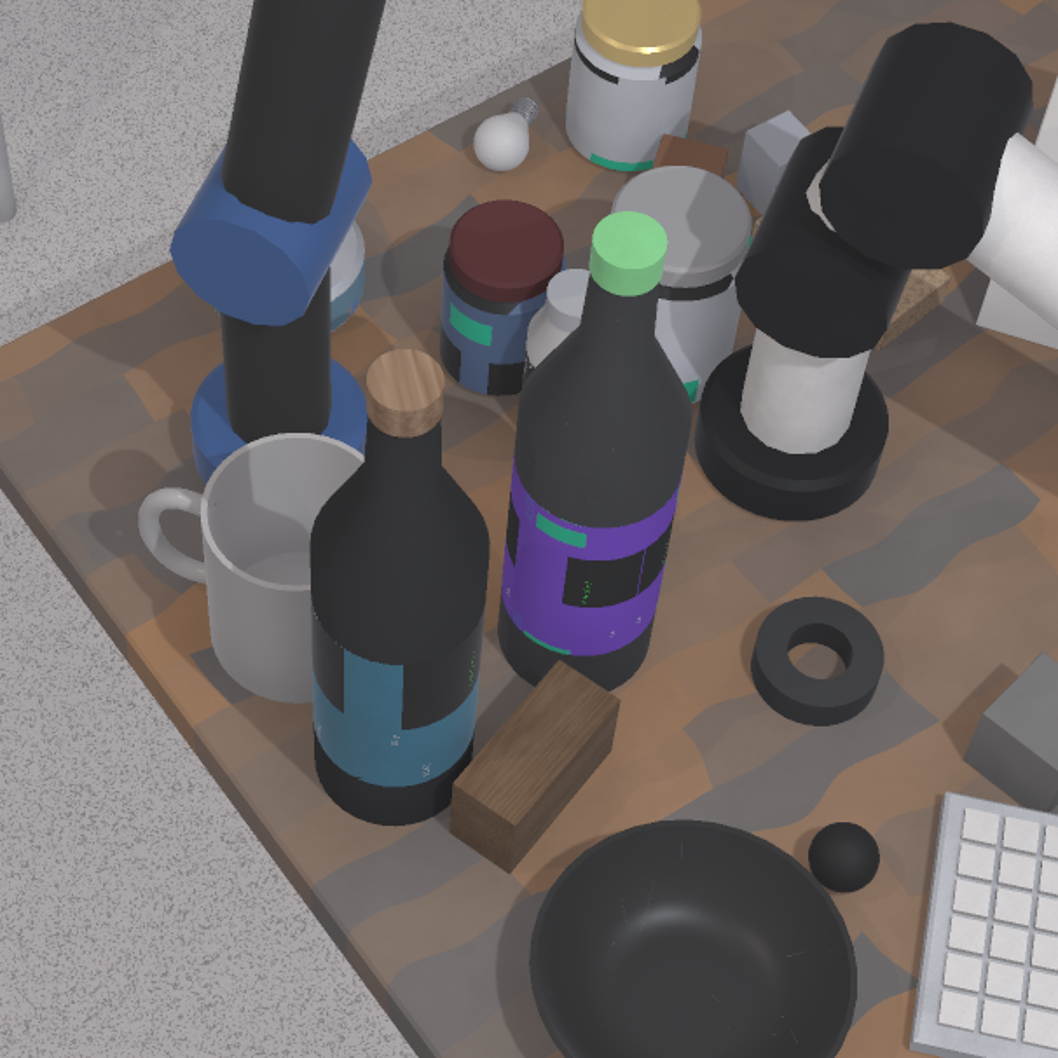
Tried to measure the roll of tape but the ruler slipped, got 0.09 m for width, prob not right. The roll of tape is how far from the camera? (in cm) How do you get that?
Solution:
Actual size ≈ 6.1 cm
Endpoints: (754, 645), (878, 676)
Apparent size = √((878 − 754)² + (676 − 645)²) = 128 px
Focal length ≈ 2570 px
Depth = focal length × actual size ÷ apparent size = 2570 × 6.1 ÷ 128 = 122.5 cm
